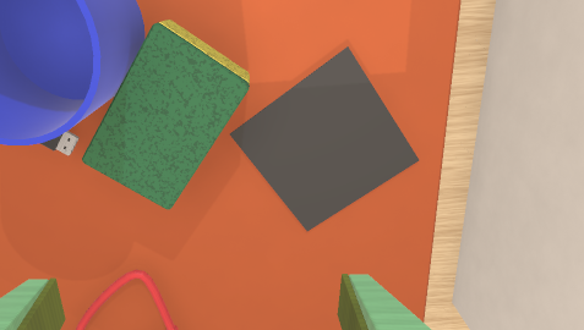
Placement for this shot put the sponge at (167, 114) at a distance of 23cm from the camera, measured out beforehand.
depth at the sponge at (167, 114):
23cm.
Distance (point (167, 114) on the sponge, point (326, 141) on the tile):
10cm.
